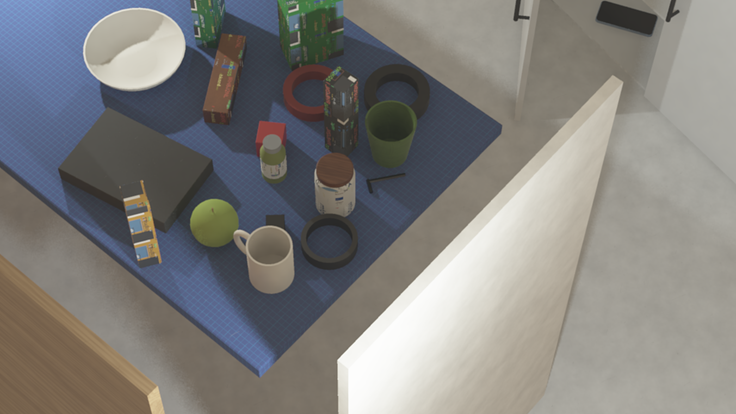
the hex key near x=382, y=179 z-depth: 2.6 m
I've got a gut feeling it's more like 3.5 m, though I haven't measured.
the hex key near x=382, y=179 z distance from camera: 2.6 m
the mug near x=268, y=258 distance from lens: 2.5 m
